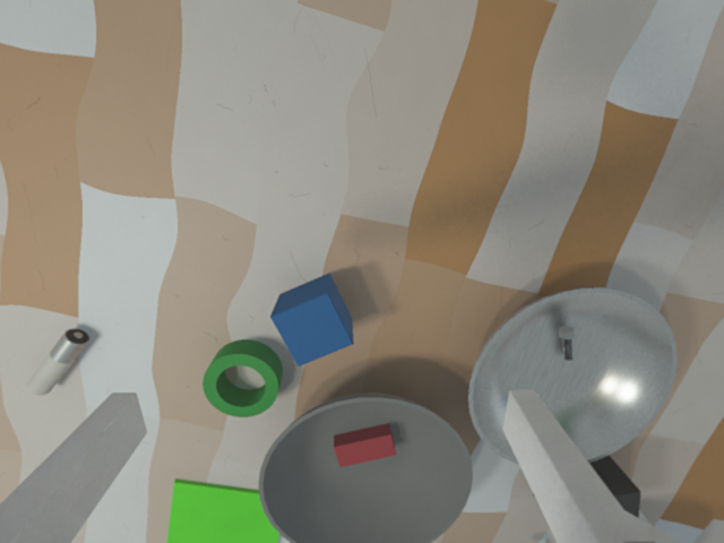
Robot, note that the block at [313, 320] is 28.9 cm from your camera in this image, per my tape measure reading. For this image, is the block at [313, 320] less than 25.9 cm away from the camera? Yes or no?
No

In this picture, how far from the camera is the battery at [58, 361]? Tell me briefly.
32.1 cm from the camera.

